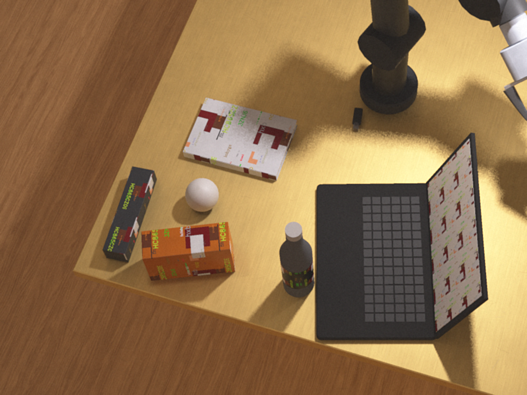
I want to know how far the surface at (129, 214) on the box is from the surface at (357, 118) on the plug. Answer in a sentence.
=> I get 51 centimeters.
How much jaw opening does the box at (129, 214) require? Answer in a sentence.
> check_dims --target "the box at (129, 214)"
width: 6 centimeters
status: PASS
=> You said it's 6 centimeters.
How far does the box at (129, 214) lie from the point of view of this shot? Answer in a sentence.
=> It's 227 centimeters away.
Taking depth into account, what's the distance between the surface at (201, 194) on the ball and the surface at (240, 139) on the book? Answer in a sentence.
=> I get 19 centimeters.
